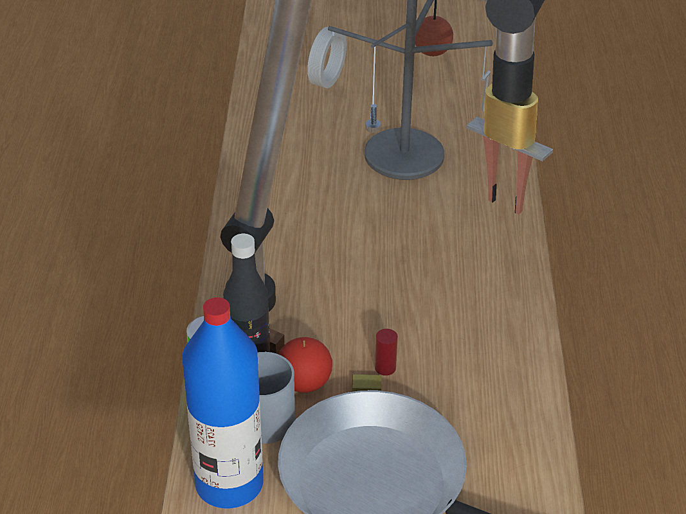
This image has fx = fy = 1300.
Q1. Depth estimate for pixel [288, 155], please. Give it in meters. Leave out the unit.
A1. 2.21

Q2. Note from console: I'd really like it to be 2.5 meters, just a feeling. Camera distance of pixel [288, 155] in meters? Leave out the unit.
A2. 2.21

